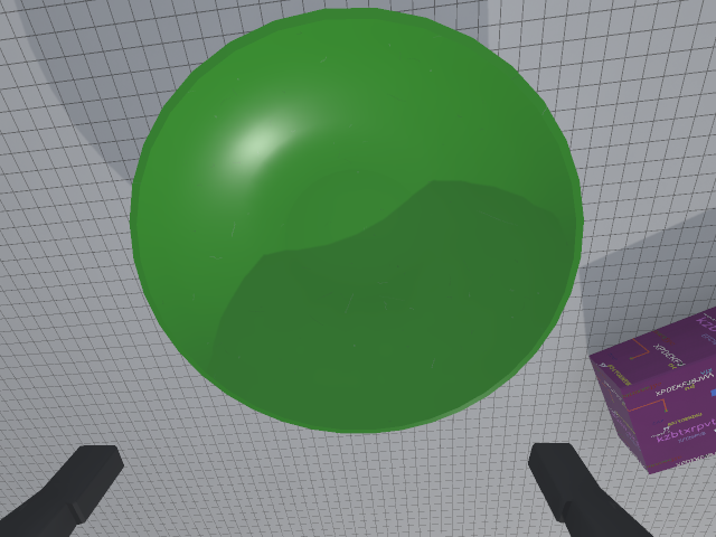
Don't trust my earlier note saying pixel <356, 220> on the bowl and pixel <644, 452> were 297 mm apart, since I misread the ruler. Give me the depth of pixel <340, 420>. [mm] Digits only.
189
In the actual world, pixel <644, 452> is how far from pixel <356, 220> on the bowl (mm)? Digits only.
234
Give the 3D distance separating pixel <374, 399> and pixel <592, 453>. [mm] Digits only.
194
